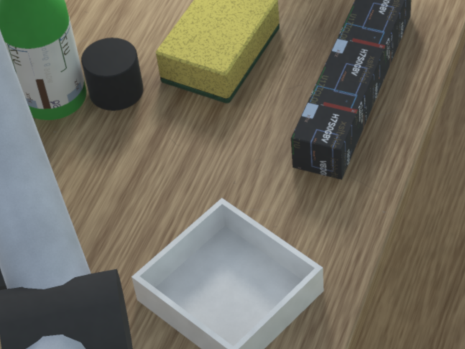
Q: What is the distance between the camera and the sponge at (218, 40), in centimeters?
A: 114.5
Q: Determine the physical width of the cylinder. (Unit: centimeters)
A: 4.8
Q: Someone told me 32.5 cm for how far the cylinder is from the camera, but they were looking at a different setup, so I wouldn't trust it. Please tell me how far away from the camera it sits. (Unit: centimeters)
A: 111.1
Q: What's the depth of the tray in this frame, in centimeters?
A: 102.4
